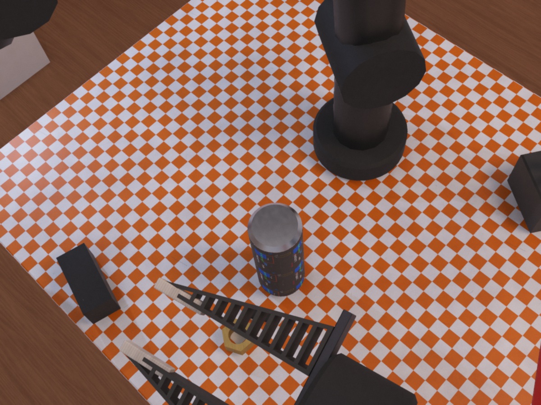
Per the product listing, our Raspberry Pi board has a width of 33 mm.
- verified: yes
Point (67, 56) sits 2102 mm from the camera.
